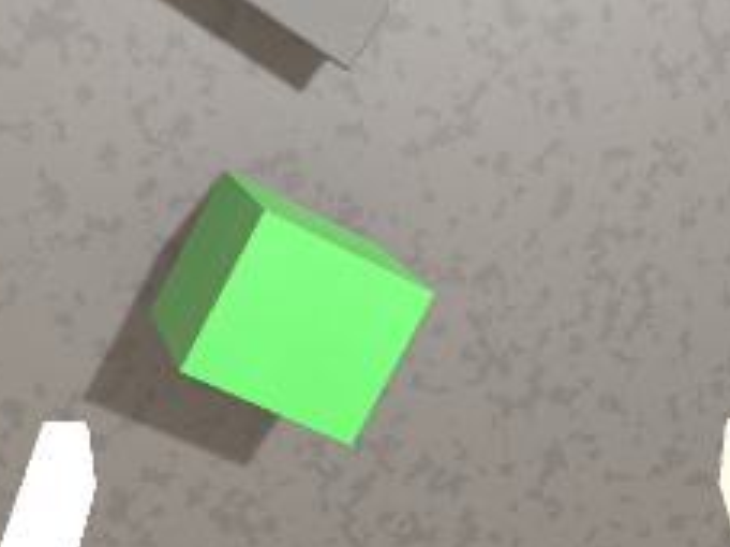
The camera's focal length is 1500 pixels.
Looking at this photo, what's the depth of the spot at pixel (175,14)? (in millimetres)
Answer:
409
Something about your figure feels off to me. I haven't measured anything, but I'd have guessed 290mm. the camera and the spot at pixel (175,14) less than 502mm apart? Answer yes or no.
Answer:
yes
